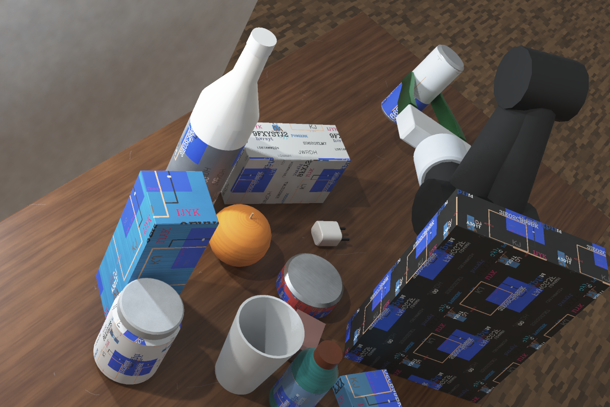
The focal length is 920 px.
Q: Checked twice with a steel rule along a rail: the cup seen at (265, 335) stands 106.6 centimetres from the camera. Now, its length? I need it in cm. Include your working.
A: Depth ≈ 106.6 cm (from the question)
Opposite edges: (215, 375), (291, 307)
Size in the image = √((291 − 215)² + (375 − 307)²) = 102 px
Physical size = depth × size in the image / focal length = 106.6 × 102 / 920 = 11.8 cm
